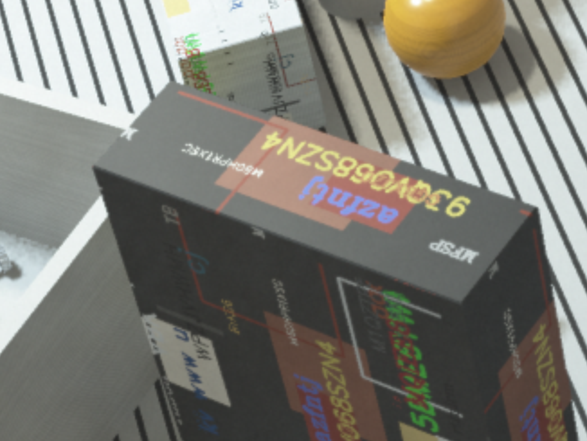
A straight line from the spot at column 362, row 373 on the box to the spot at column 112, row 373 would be 26.8cm long.
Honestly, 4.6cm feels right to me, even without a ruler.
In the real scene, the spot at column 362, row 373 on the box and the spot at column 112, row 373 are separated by 26.8cm, point to point.
